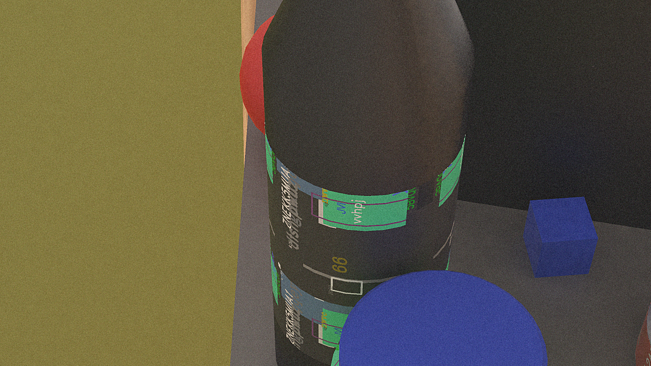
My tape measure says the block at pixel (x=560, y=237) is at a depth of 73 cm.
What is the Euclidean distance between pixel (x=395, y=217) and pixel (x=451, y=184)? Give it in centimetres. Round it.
4 cm
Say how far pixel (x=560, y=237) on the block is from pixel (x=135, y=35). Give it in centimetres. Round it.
185 cm
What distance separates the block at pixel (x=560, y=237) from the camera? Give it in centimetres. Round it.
73 cm
